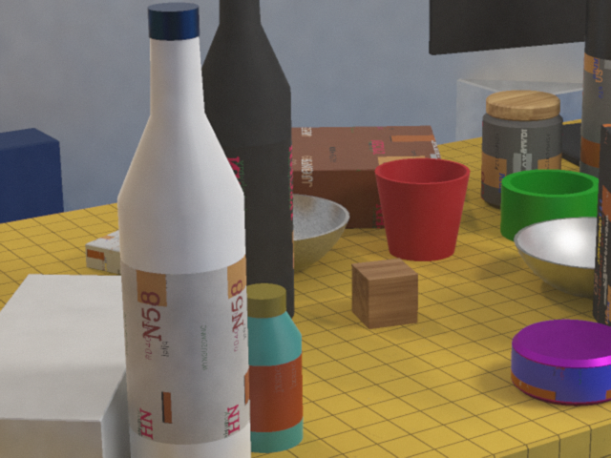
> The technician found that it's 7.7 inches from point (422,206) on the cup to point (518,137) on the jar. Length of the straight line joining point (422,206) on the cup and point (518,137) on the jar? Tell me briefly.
It comes to 7.7 inches.
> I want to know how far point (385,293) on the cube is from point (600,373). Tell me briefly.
I get 9.1 inches.
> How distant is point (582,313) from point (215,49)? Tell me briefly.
I get 15.6 inches.
